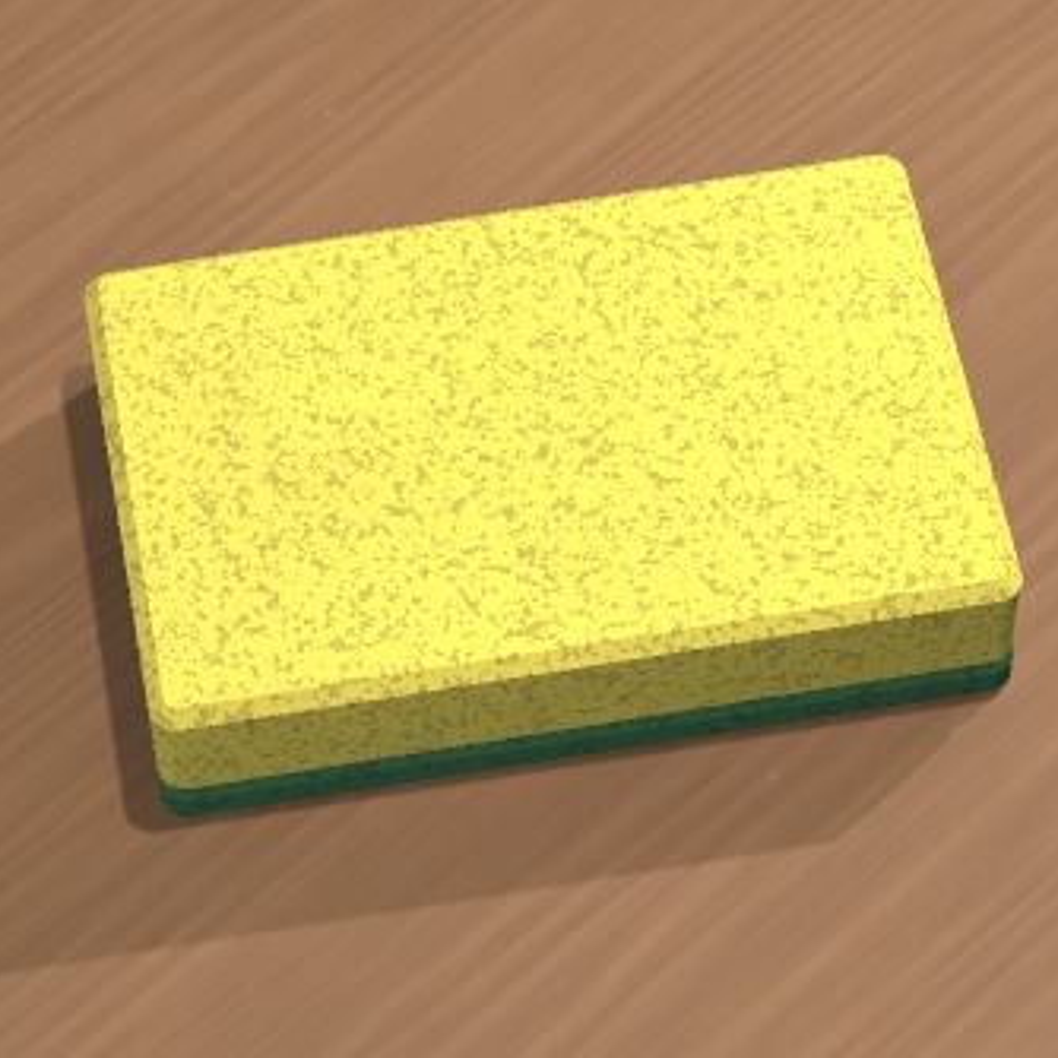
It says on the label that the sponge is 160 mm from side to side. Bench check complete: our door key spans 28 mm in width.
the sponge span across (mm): 160
